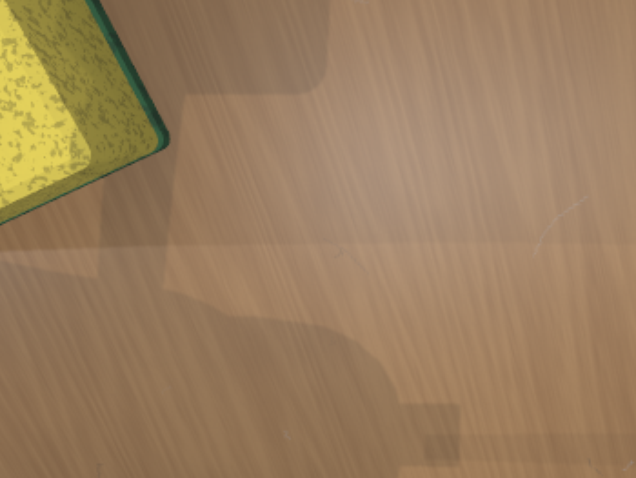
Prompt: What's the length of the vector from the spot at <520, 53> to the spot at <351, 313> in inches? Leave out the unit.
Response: 2.8

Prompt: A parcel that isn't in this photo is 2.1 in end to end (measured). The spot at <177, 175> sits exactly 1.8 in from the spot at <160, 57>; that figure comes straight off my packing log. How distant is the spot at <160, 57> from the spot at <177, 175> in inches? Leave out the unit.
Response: 1.8

